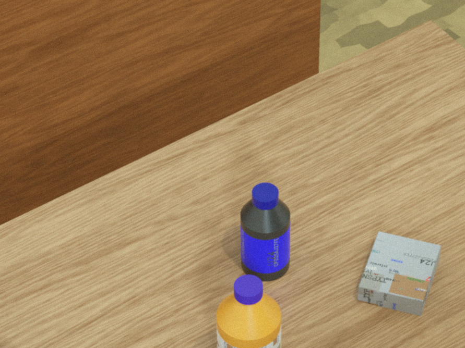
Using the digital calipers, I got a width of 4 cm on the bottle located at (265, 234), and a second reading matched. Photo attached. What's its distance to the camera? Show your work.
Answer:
Physical size ≈ 4.0 cm (from the question)
Edge pixels: (240, 232), (289, 232)
Apparent size = 289 - 240 = 49 px
Focal length ≈ 1650 px
Distance from the camera = focal length · physical size / apparent size = 1650 · 4.0 / 49 = 134.7 cm
